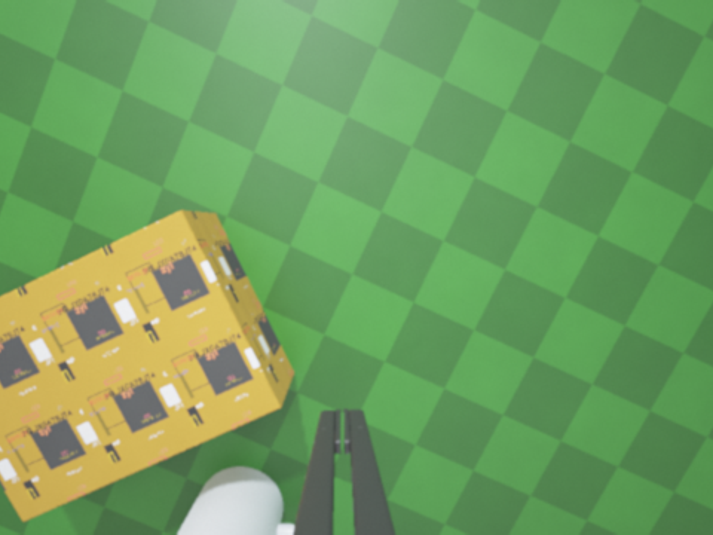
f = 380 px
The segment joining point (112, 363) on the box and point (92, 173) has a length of 5.4 inches.
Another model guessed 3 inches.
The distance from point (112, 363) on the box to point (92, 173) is 5.4 inches.
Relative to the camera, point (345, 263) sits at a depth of 10.8 inches.
